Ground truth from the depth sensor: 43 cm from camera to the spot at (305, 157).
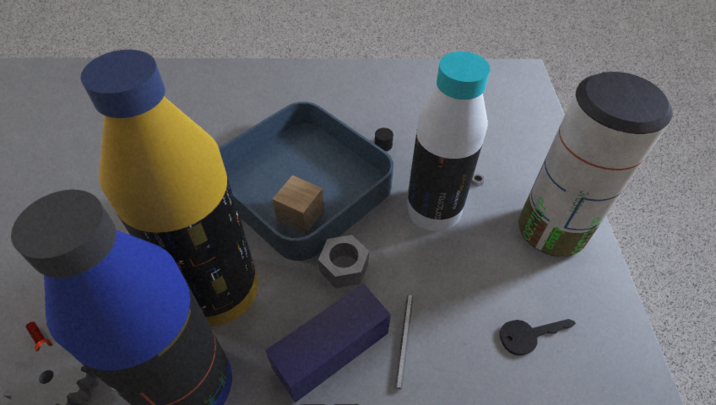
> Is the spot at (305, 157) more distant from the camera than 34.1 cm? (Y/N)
Y
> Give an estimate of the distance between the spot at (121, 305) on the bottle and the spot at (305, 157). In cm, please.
It comes to 25.6 cm.
